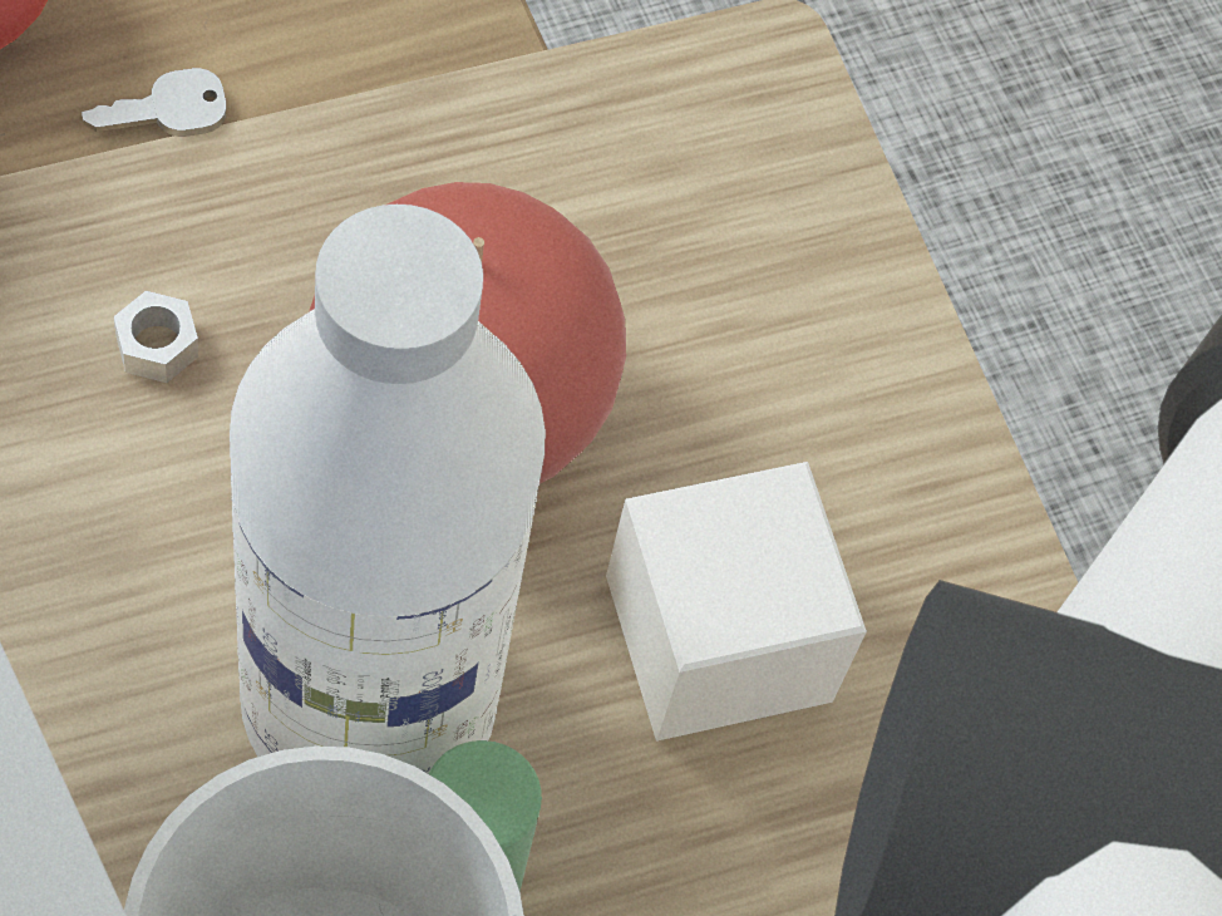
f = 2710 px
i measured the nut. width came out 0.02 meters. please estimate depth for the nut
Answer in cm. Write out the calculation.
Physical span = 2.0 cm (given)
Opposite edges: (118, 346), (194, 327)
Apparent span = sqrt((194 - 118)^2 + (346 - 327)^2) = 78 px
Distance from the camera = focal length * physical span / apparent span = 2710 * 2.0 / 78 = 69.5 cm
